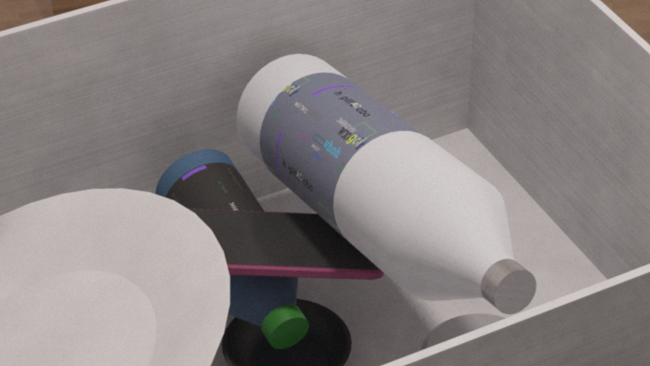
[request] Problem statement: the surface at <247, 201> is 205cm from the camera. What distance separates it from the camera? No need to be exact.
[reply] No need to estimate: it's 205cm.
